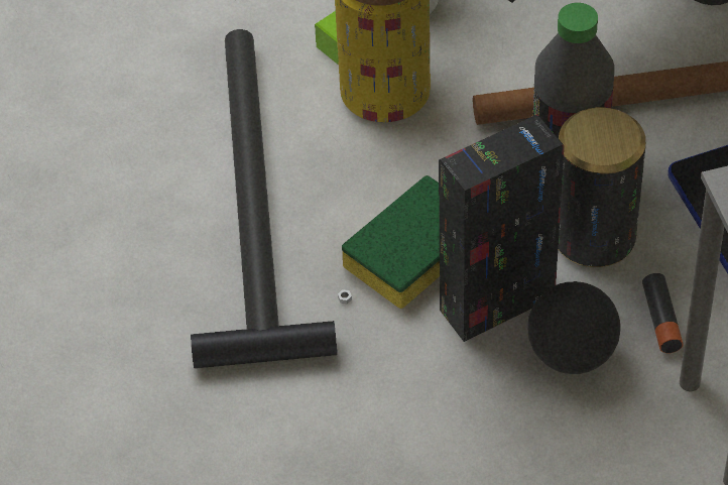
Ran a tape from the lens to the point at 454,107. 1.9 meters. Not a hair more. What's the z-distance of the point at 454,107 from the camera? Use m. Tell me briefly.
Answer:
That's given as 1.9 meters.
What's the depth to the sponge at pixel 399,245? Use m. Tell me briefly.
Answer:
Depth: 1.77 meters.
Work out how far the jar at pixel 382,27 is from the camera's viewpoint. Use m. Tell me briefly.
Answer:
1.8 meters.
